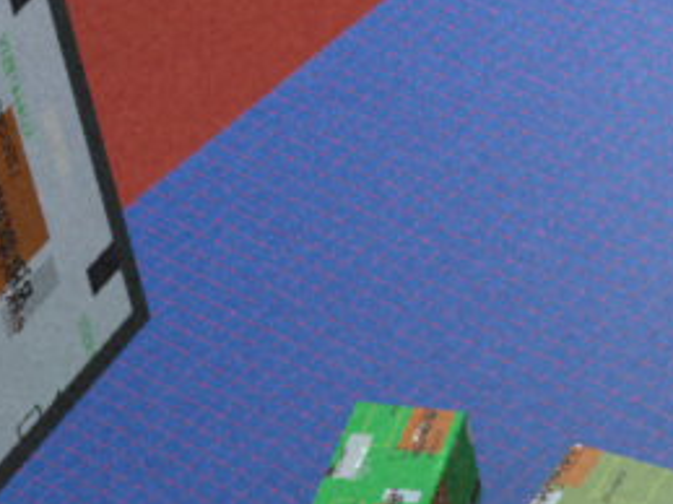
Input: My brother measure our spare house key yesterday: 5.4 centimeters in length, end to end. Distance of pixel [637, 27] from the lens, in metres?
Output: around 1.519 m
